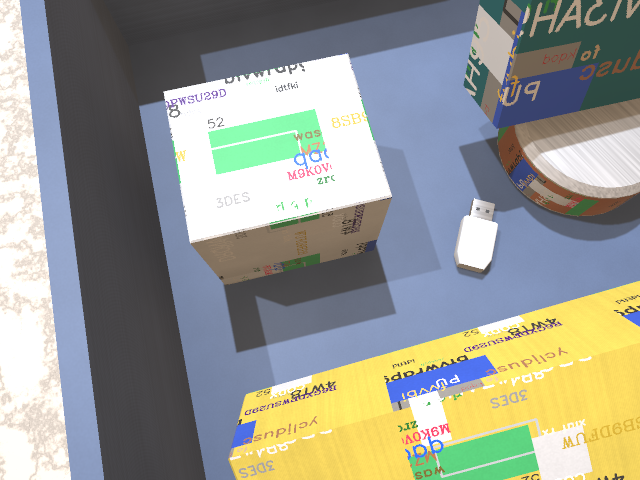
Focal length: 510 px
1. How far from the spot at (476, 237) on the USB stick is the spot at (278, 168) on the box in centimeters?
12.2 cm
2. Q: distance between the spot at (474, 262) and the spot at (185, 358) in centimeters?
16 cm
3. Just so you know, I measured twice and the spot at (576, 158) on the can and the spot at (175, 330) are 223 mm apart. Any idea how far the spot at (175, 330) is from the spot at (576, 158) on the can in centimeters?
22.3 cm
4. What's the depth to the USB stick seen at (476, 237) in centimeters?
27.5 cm
